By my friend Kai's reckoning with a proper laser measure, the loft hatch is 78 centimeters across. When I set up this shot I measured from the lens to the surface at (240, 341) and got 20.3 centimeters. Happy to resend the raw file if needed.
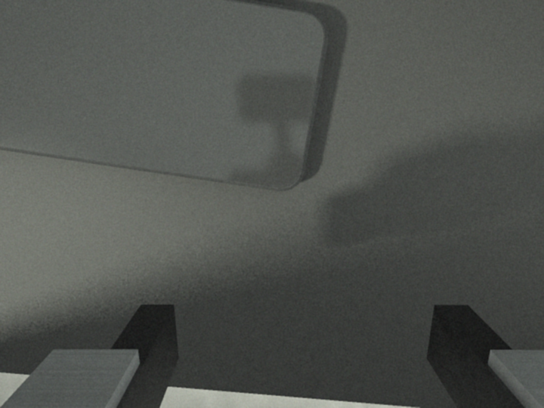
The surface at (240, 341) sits 20.3 centimeters from the camera.
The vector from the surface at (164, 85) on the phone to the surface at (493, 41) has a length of 15.2 centimeters.
